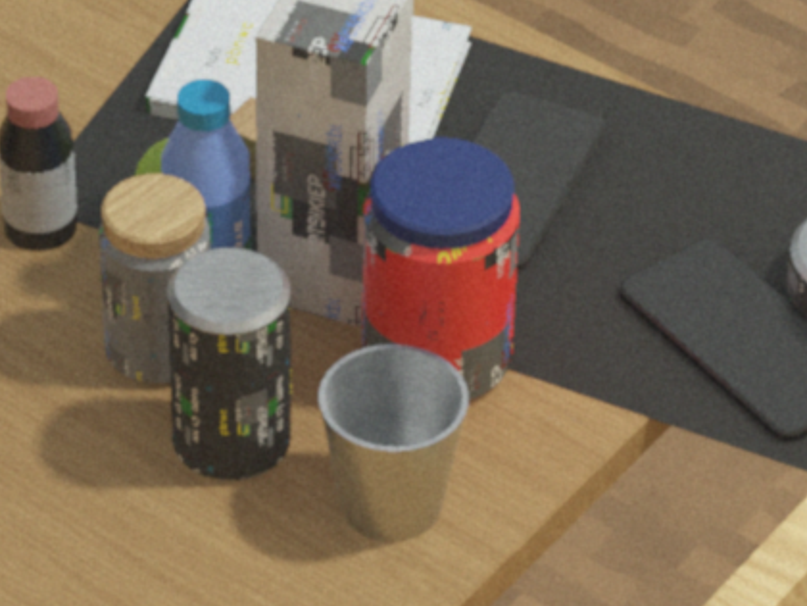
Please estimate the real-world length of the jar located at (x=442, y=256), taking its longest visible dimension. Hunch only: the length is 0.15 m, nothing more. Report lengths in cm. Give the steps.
Distance from the camera: about 210.9 cm
Edge pixels: (438, 354), (442, 138)
Size in the image = sqrt((442 - 438)^2 + (354 - 138)^2) = 216 px
Focal length: about 3830 px
Physical size = distance from the camera * size in the image / focal length = 210.9 * 216 / 3830 = 11.9 cm
